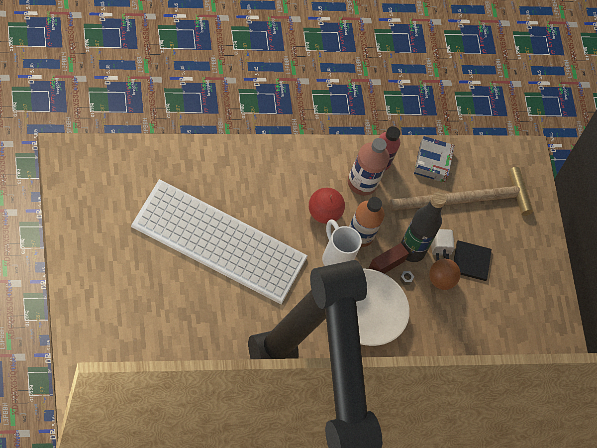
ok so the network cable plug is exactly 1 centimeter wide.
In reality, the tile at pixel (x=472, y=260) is 8 centimeters wide.
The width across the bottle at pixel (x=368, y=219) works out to 6 centimeters.
